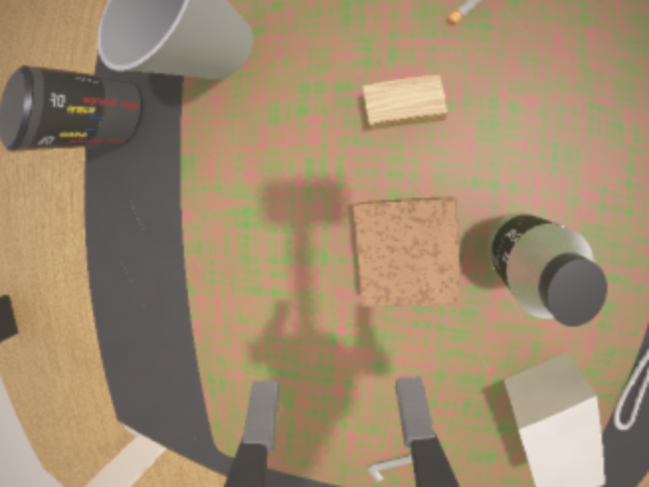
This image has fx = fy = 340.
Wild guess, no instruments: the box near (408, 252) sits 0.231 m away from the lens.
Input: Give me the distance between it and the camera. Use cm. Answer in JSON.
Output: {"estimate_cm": 19.8}
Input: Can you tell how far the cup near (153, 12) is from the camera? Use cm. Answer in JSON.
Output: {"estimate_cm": 18.7}
